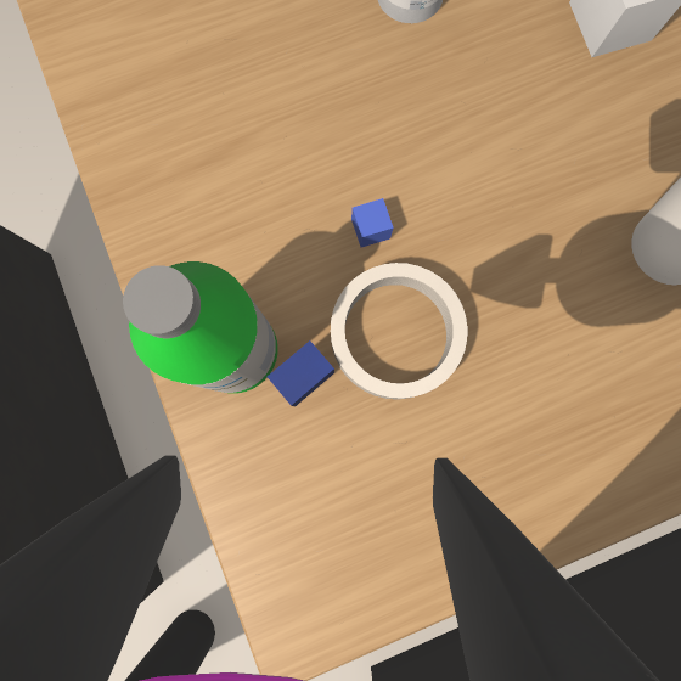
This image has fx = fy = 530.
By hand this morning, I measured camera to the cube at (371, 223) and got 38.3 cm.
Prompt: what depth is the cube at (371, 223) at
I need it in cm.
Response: 38.3 cm.

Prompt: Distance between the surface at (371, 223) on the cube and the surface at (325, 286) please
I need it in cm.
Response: 5.8 cm.

